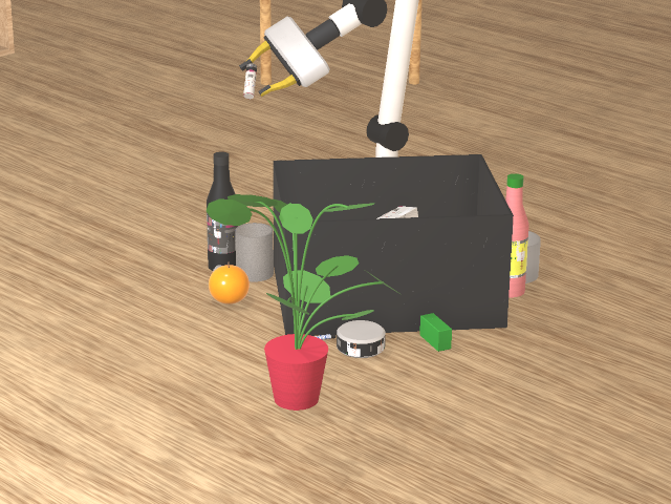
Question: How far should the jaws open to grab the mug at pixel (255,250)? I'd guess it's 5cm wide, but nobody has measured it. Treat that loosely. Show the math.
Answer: Distance from the camera ~ 313.6 cm
Edges: (236, 252), (273, 252)
Apparent size = 273 - 236 = 37 px
Focal length ~ 1650 px
Real size = distance from the camera * apparent size / focal length = 313.6 * 37 / 1650 = 7.0 cm
